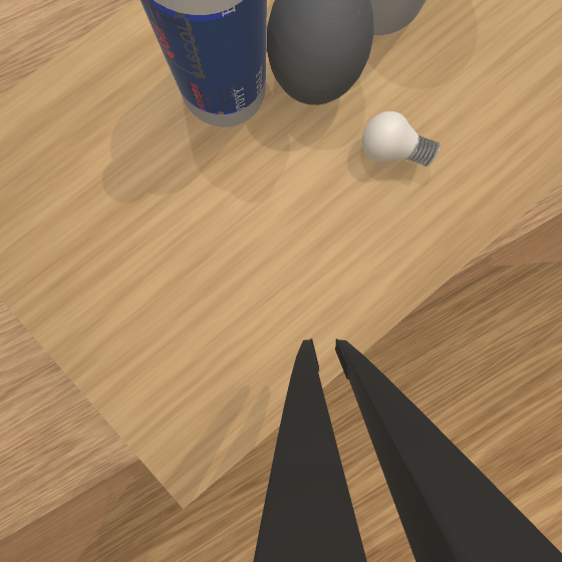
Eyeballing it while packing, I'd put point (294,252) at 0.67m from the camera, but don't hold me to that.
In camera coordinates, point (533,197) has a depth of 0.216m.
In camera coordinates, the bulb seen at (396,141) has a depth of 0.179m.
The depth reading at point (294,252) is 0.203m.
